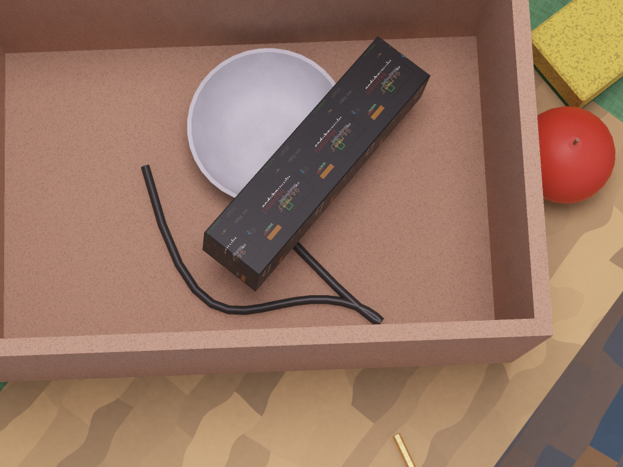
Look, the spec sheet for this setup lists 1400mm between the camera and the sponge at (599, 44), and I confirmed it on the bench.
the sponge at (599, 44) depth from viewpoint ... 1400mm.
